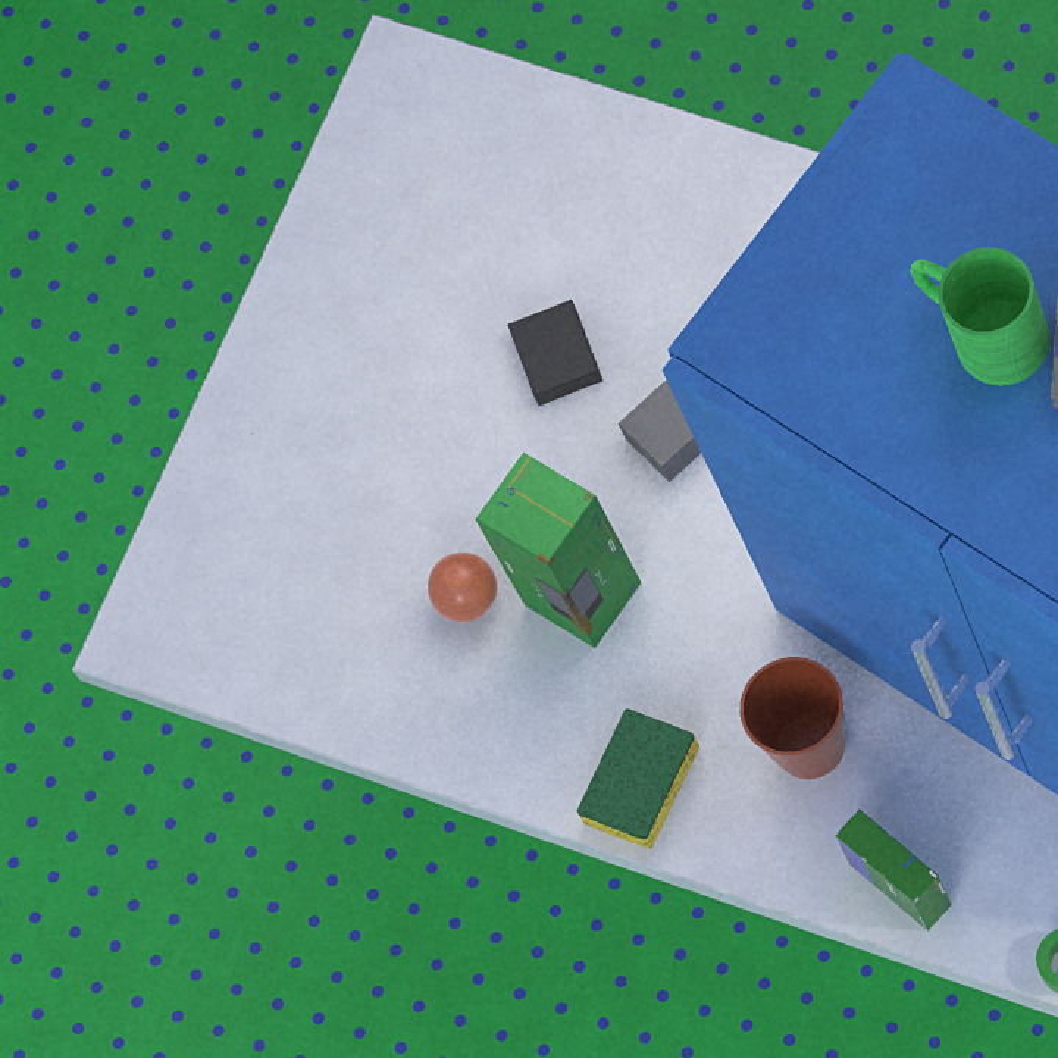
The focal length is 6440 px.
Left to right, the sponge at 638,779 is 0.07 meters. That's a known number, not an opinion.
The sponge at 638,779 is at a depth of 5.33 meters.
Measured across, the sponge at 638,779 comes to 0.07 meters.
